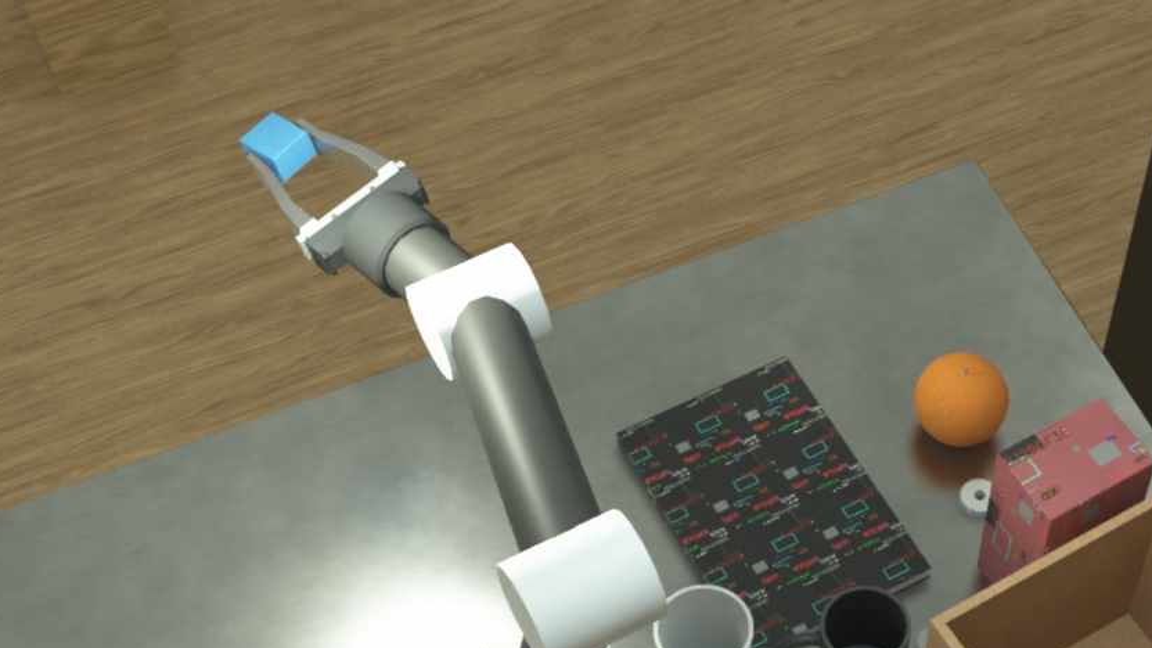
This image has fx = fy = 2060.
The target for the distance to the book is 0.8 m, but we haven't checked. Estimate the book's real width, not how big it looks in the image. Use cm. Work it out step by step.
Distance ~ 160.5 cm
Edges: (689, 558), (853, 455)
Span in the image = sqrt((853 - 689)**2 + (558 - 455)**2) = 194 px
Actual span = distance * span in the image / focal length = 160.5 * 194 / 2060 = 15.1 cm
